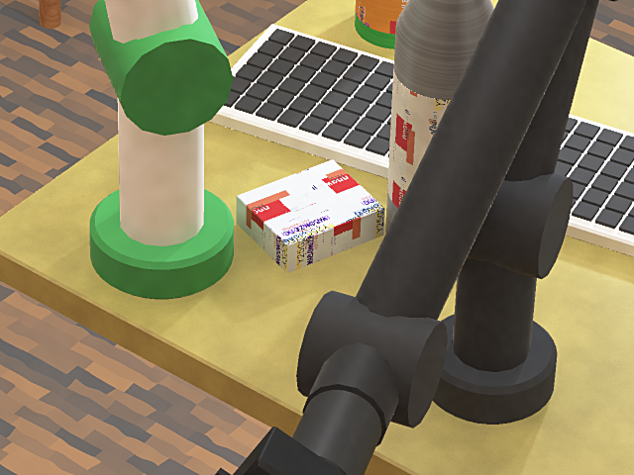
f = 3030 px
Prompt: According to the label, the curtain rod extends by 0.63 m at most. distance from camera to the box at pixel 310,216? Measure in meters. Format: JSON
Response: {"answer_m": 2.24}

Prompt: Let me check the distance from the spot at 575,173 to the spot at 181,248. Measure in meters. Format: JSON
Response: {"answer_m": 0.32}

